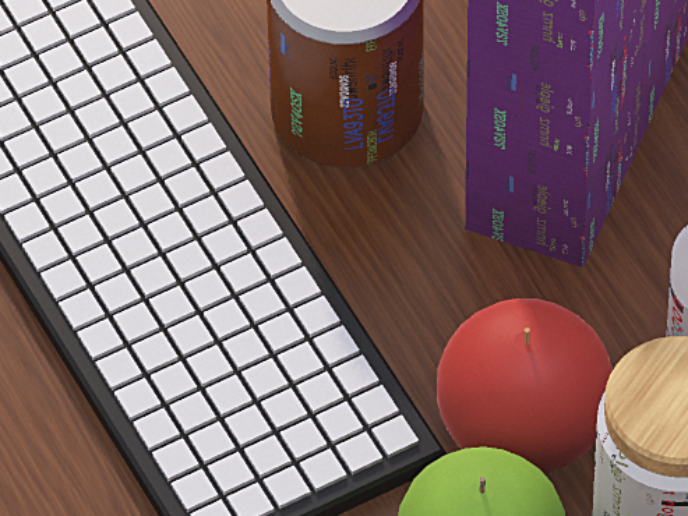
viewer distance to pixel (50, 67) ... 9.2 feet
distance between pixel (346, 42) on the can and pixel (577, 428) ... 0.7 feet
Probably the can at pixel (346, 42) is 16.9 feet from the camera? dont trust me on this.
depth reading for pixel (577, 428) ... 8.7 feet
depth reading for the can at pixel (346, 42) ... 8.8 feet
